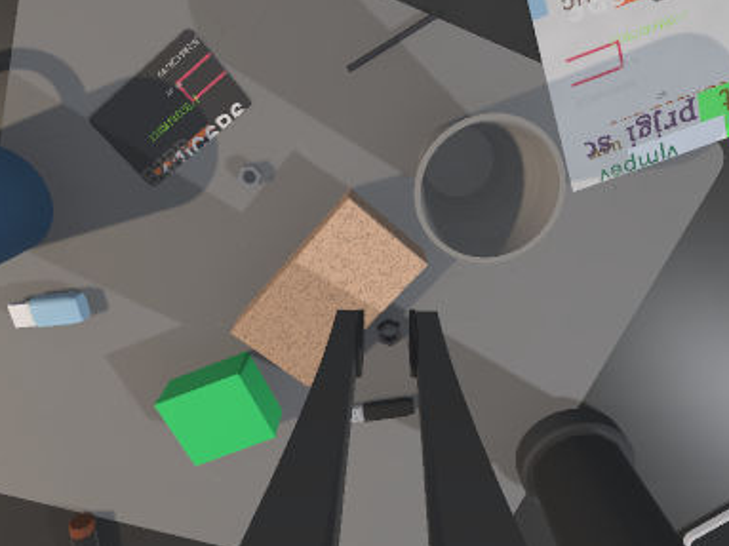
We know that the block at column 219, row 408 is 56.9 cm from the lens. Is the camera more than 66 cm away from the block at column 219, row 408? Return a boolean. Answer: False
